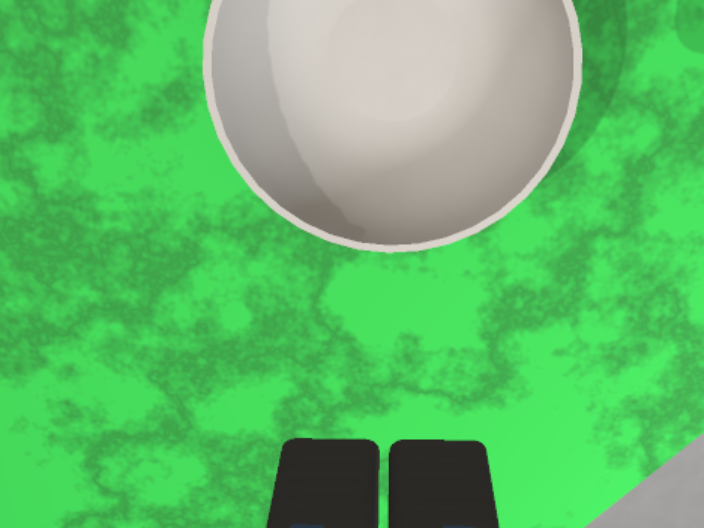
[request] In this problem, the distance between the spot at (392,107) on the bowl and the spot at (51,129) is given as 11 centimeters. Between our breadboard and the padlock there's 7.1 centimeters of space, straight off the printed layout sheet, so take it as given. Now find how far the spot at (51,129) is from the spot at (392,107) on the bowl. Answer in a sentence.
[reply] It's 11 centimeters.
